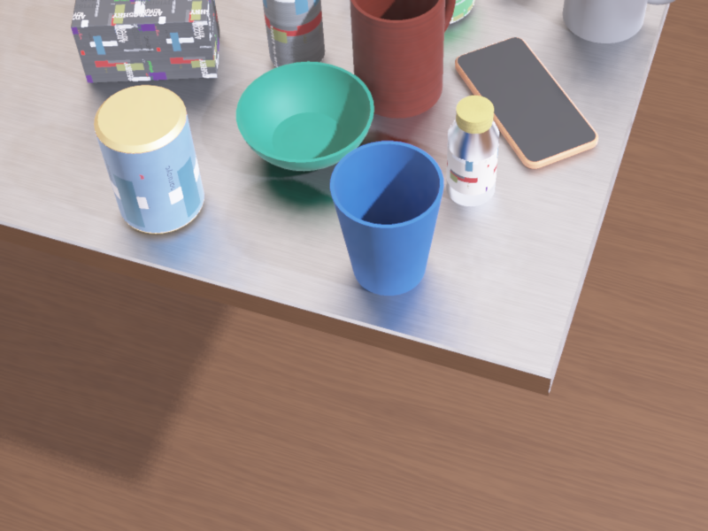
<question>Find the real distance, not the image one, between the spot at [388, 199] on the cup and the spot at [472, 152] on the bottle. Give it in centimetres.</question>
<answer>7.8 cm</answer>
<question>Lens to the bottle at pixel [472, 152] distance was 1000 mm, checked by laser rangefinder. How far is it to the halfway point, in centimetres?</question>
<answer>50 cm</answer>
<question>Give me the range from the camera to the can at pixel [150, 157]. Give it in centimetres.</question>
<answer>97 cm</answer>
